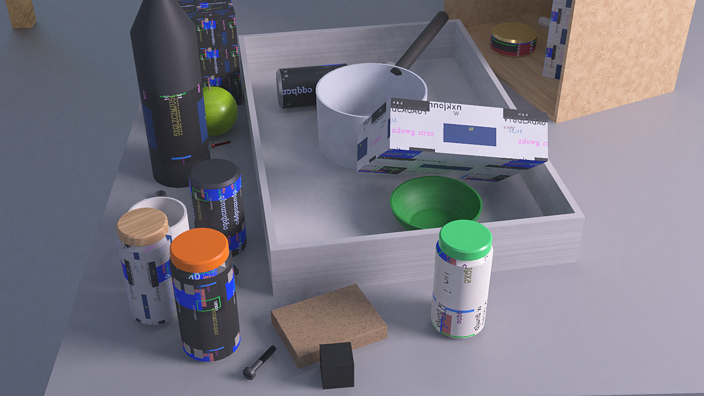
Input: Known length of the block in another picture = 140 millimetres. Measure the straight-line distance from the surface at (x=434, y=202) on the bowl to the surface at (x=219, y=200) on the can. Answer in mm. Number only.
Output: 317
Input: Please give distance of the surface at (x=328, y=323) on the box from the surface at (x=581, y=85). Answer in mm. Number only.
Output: 645
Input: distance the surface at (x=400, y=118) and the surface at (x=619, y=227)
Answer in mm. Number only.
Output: 359
